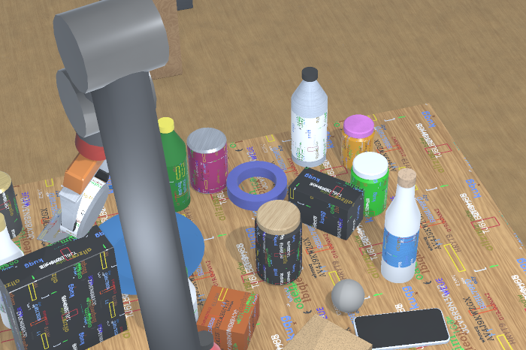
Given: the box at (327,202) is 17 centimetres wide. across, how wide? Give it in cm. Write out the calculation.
Actual size = 17.0 cm (from the question)
Answer: 17.0 cm
